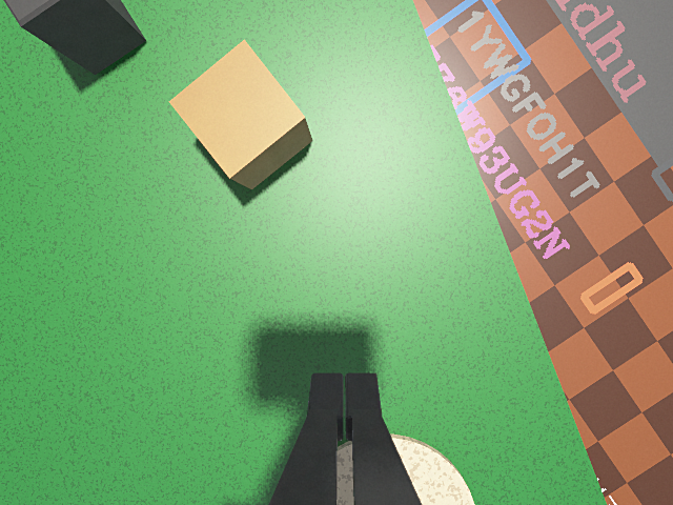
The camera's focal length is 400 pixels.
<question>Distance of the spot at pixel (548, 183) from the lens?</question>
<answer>roughly 0.196 metres</answer>
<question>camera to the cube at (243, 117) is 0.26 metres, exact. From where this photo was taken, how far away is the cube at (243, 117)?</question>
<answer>0.26 metres</answer>
